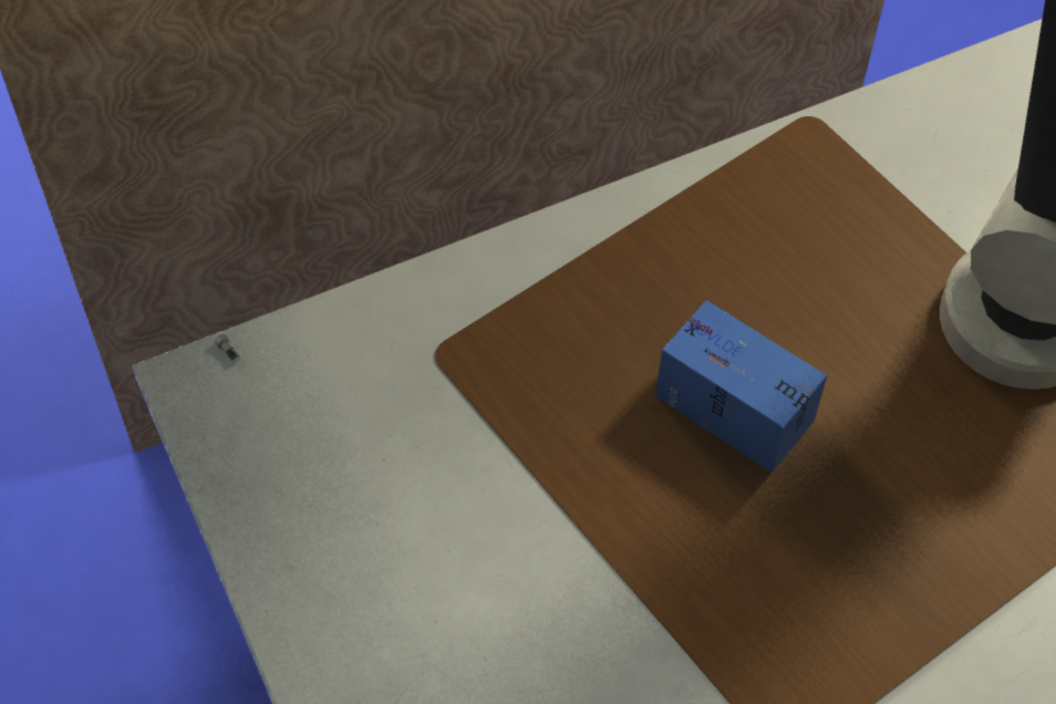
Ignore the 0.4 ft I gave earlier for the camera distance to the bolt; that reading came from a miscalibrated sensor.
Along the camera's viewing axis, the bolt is 5.3 ft out.
